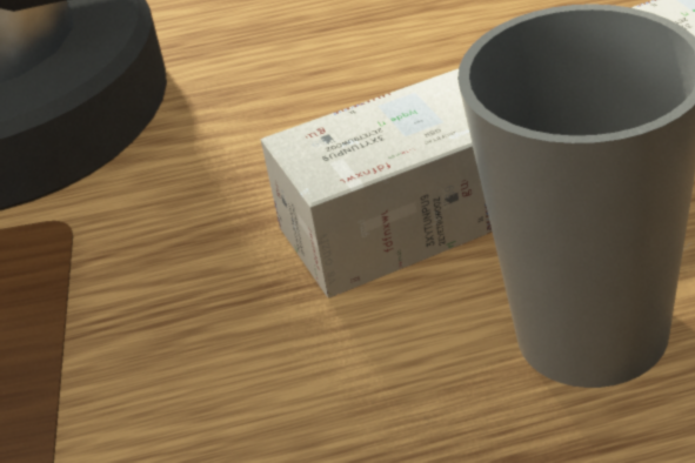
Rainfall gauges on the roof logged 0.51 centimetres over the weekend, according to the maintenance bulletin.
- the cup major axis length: 11 centimetres
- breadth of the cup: 6 centimetres
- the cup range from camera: 34 centimetres
